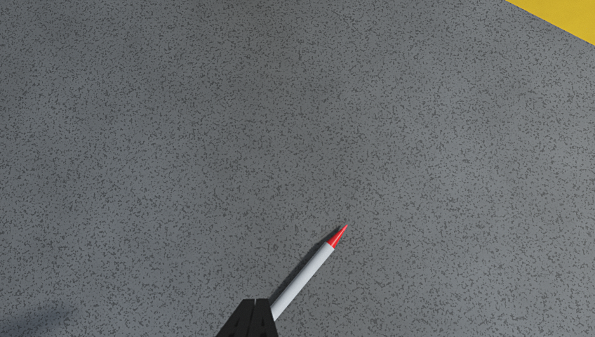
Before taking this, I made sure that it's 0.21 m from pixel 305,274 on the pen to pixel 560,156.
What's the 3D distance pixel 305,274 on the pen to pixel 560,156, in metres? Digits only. 0.21
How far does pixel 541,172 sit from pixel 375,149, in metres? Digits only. 0.123
